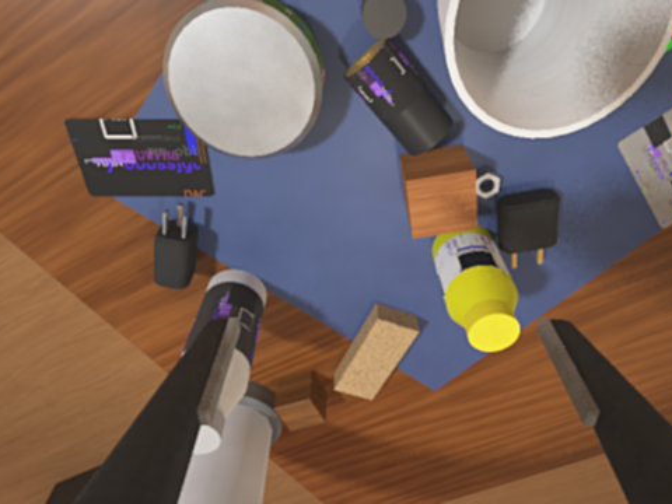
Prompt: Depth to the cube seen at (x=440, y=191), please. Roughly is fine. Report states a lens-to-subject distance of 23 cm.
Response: I'll go with the given 23 cm.

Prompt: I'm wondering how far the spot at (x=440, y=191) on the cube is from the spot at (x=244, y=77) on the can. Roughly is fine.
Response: Straight line: 11 cm.

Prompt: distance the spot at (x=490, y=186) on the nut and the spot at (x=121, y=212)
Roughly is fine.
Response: I get 22 cm.

